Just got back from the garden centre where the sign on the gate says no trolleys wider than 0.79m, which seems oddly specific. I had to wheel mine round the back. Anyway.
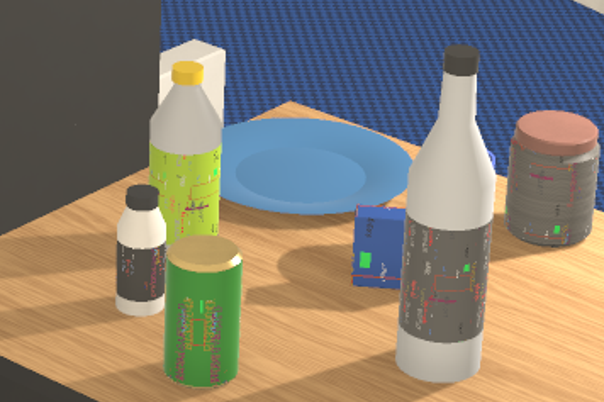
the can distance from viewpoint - 2.17m
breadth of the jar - 0.09m
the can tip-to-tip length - 0.13m
